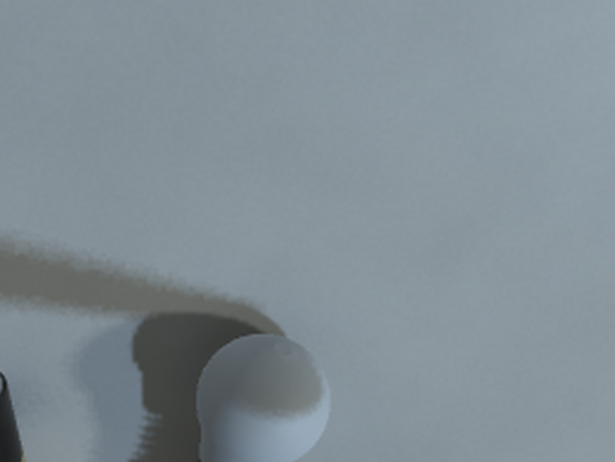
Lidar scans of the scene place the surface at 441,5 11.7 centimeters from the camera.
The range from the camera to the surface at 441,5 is 11.7 centimeters.
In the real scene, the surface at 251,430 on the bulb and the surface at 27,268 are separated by 3.6 centimeters, point to point.
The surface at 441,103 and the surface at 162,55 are 3.3 centimeters apart.
